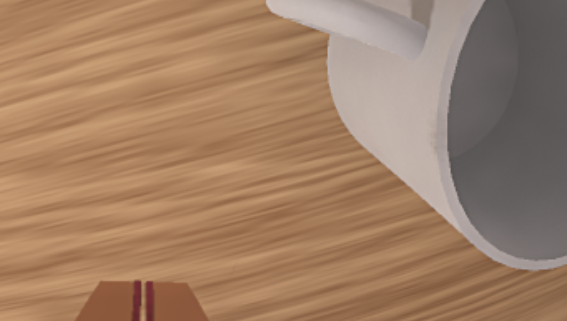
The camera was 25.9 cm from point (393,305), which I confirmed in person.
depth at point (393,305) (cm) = 25.9
